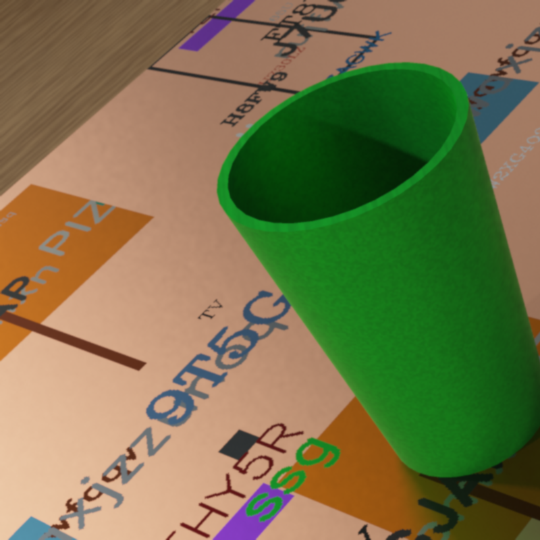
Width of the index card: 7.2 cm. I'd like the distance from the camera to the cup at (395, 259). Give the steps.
Real size ≈ 5.7 cm
Edge pixels: (291, 305), (507, 245)
Size in pixels = √((507 - 291)² + (305 - 245)²) = 224 px
Focal length ≈ 1600 px
Distance from the camera = focal length × real size / size in pixels = 1600 × 5.7 / 224 = 40.7 cm
